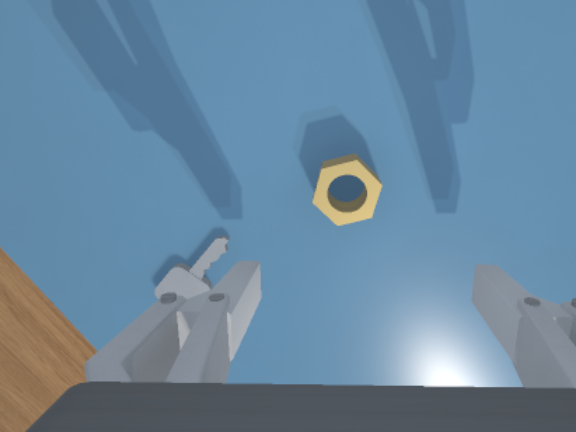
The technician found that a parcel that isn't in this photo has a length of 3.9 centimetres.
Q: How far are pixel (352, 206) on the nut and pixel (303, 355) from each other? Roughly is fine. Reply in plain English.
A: The Euclidean distance from pixel (352, 206) on the nut to pixel (303, 355) measures 9 centimetres.
